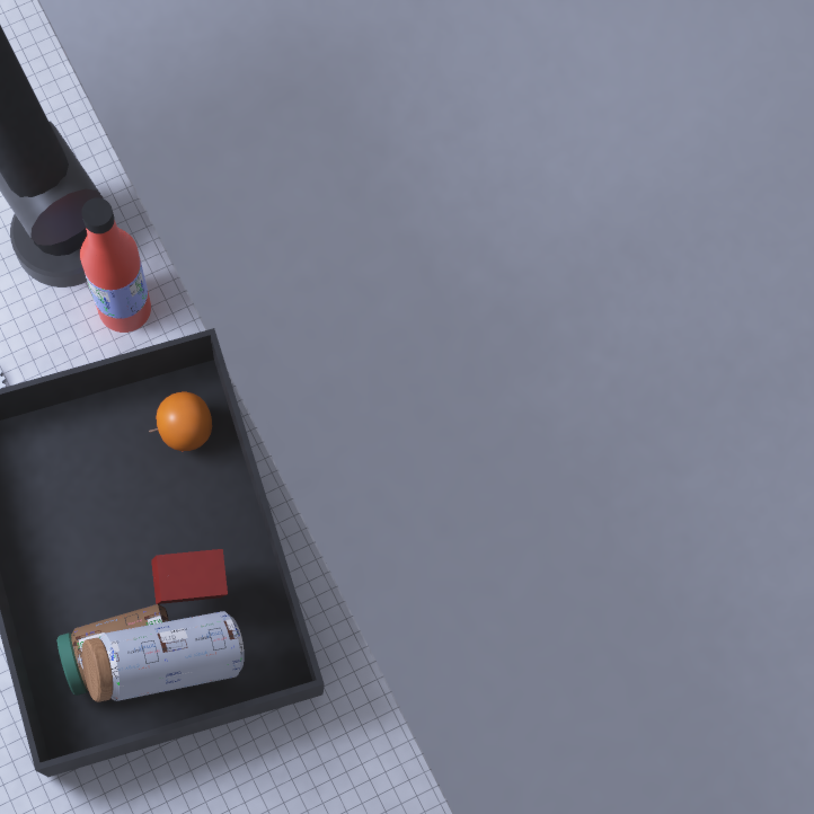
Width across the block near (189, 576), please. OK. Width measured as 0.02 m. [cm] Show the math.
True span = 2.0 cm (your figure)
There's nothing to calculate: the width is 2.0 cm.
